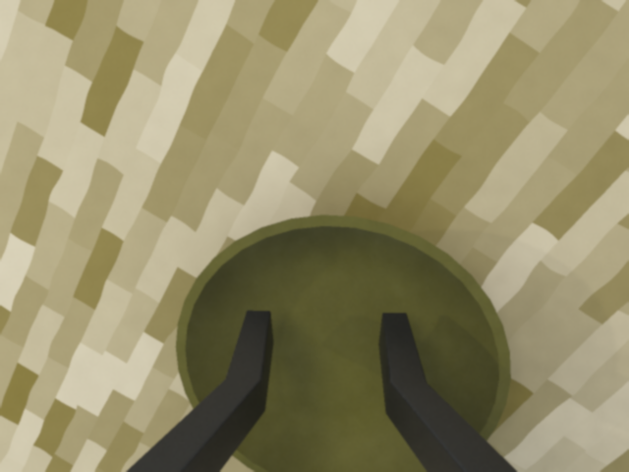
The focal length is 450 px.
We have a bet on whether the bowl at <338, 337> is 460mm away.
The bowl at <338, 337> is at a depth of 144mm.
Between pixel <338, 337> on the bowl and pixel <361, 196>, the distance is 46mm.
